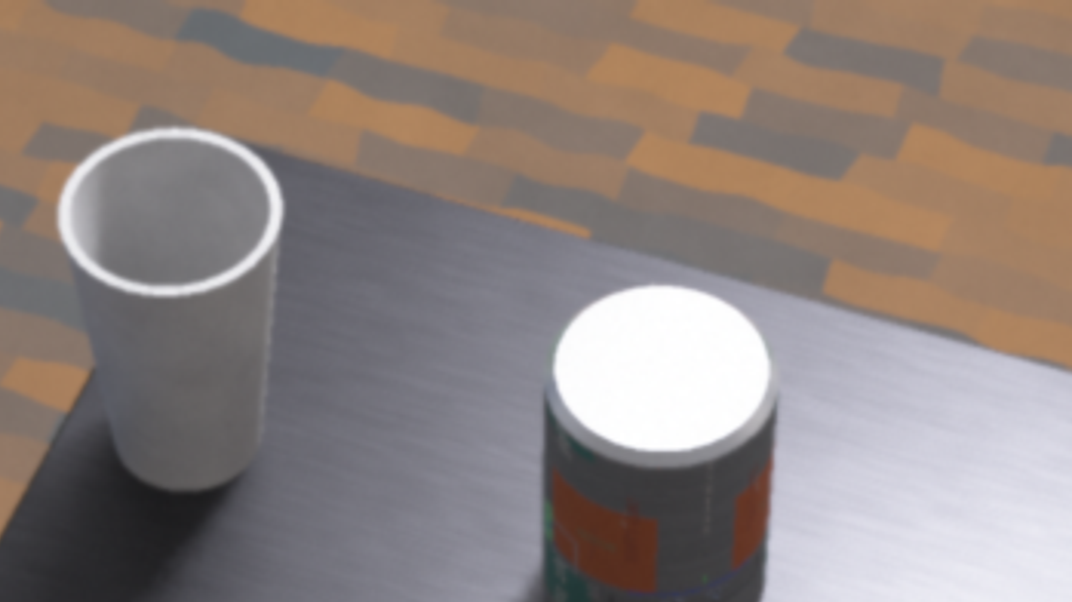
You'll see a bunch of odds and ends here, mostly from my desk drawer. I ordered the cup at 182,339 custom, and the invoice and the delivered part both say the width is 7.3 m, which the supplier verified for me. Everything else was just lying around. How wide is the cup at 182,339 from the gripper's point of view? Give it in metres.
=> It looks closer to 0.06 m, so I'd double-check that 7.3 m.
